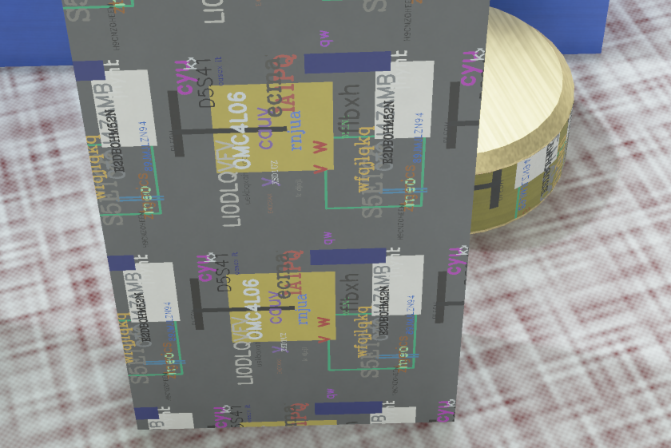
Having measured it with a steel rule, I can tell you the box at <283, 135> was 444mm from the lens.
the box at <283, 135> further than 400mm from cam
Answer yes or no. Yes.
